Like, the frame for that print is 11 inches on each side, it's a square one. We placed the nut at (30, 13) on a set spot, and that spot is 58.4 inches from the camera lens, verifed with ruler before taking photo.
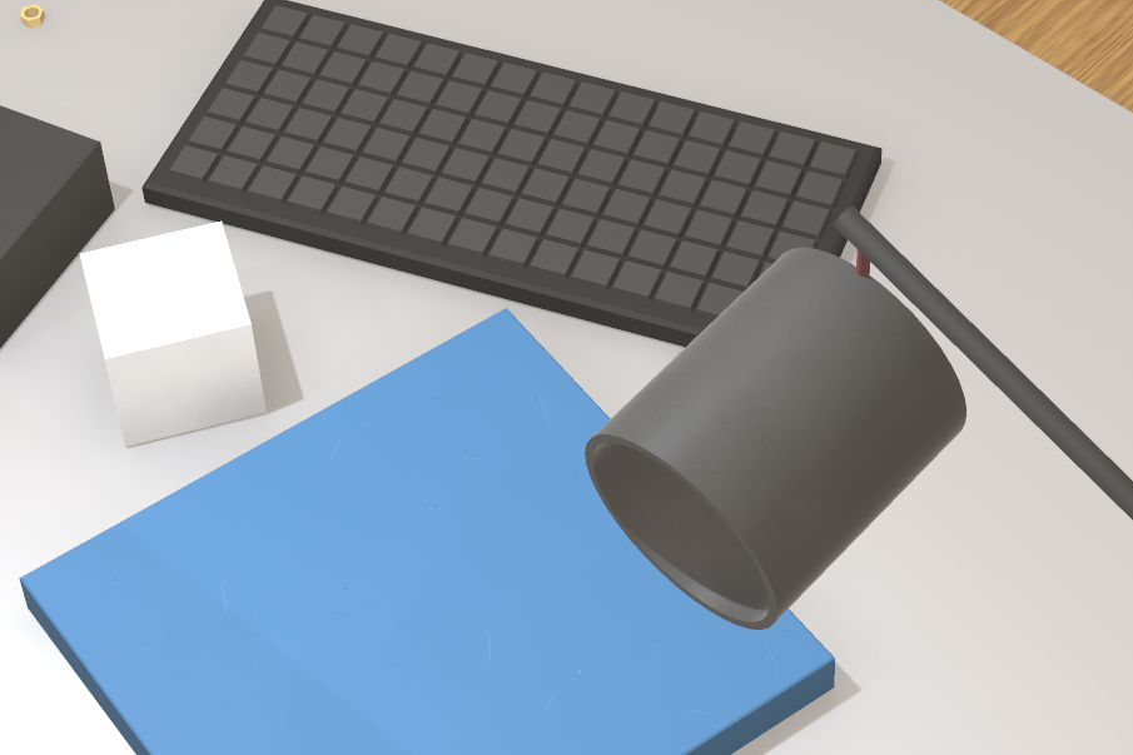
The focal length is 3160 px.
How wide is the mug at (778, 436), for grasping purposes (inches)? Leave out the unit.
2.8
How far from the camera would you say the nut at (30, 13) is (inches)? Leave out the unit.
58.4
